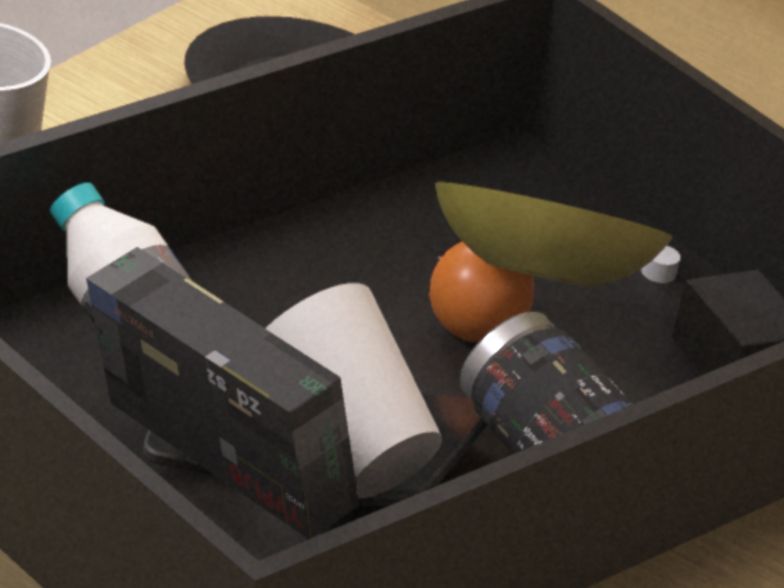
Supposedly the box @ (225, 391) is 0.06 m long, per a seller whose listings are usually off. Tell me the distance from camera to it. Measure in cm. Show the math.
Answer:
Physical size ≈ 19.0 cm
Endpoints: (89, 296), (354, 478)
Apparent size = √((354 − 89)² + (478 − 296)²) = 321 px
Focal length ≈ 3770 px
Depth = focal length × physical size ÷ apparent size = 3770 × 19.0 ÷ 321 = 223.1 cm
